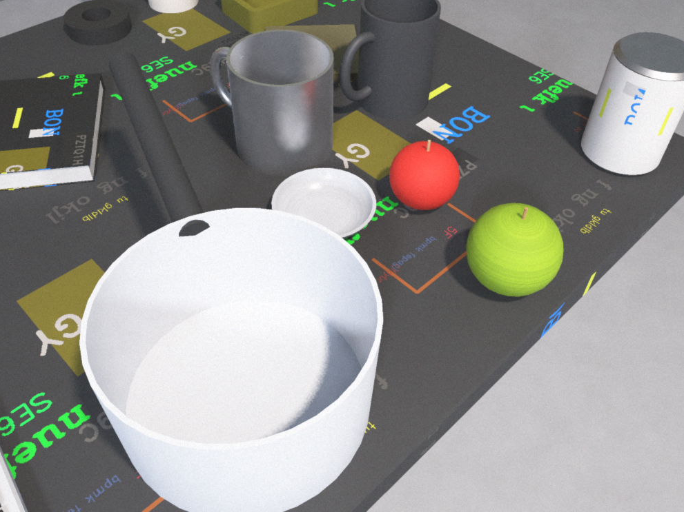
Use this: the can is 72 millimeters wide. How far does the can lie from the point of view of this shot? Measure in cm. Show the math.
Actual span = 7.2 cm (as stated)
Edge pixels: (601, 85), (677, 121)
Apparent span = sqrt((677 - 601)**2 + (121 - 85)**2) = 84 px
Focal length ~ 670 px
Distance from the camera = focal length * actual span / apparent span = 670 * 7.2 / 84 = 57.4 cm
